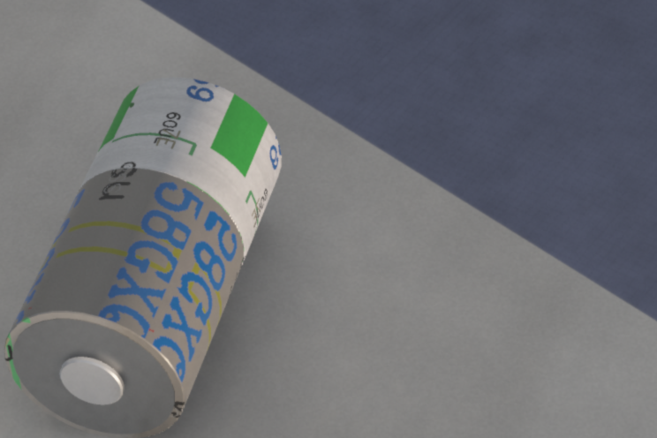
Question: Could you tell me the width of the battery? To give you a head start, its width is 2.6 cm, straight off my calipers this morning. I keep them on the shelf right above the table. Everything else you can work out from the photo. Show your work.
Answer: True span = 2.6 cm (your figure)
No estimate is needed, so the answer is 2.6 cm.
